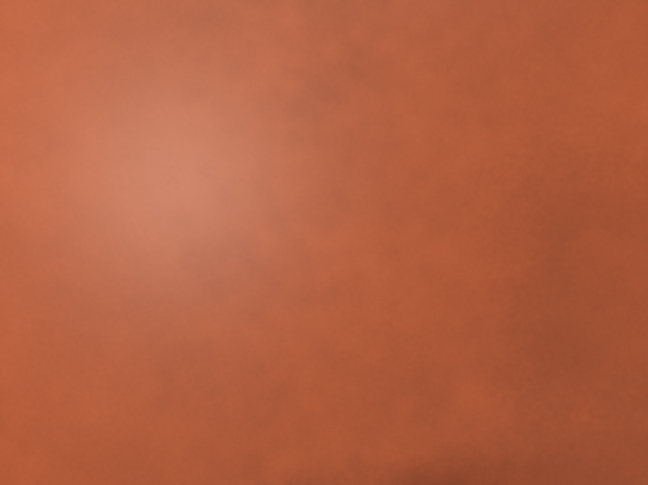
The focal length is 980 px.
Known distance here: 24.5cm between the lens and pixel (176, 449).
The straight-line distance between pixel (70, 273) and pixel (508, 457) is 12cm.
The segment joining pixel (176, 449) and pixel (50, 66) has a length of 10.1cm.
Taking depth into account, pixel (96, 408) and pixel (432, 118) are 11.1cm apart.
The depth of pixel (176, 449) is 24.5cm.
